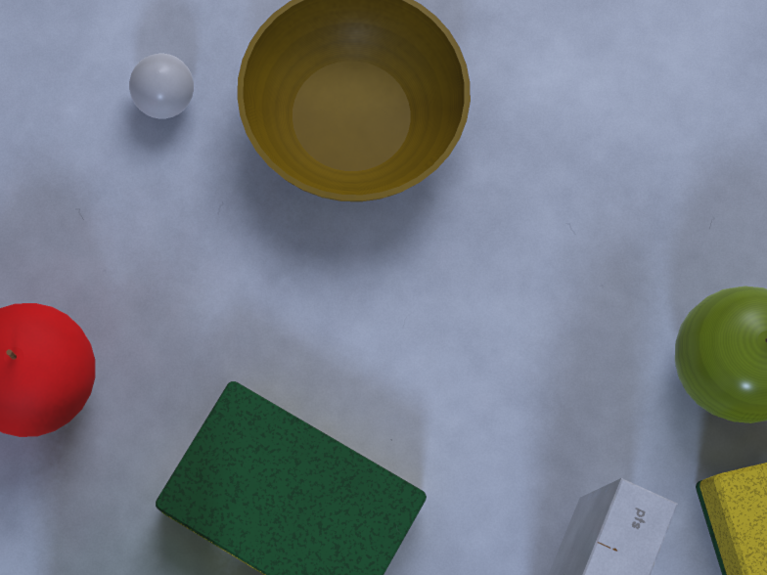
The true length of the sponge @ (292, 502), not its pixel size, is 10.9 centimeters.
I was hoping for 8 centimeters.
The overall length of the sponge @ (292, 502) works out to 10.9 centimeters.
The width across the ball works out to 3.3 centimeters.
